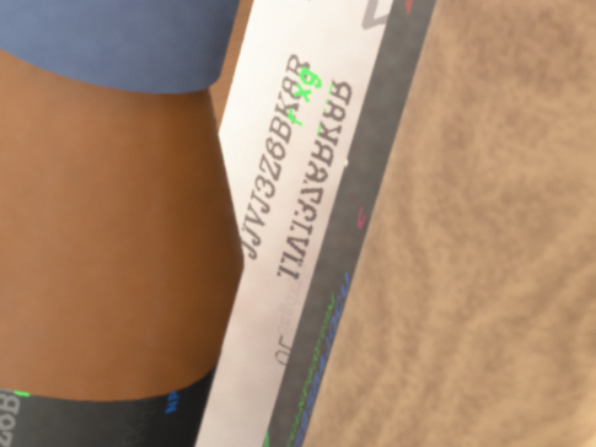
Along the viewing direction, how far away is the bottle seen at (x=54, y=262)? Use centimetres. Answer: 22cm.
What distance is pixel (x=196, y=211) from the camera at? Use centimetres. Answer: 22.9cm.
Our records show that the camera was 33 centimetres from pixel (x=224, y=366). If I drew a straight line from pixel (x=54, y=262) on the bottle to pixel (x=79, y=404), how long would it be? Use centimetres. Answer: 1.7cm.
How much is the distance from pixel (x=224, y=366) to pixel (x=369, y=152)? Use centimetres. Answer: 6.8cm.
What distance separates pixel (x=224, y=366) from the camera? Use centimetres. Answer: 33cm.
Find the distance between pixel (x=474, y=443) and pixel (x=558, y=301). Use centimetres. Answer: 1.4cm.
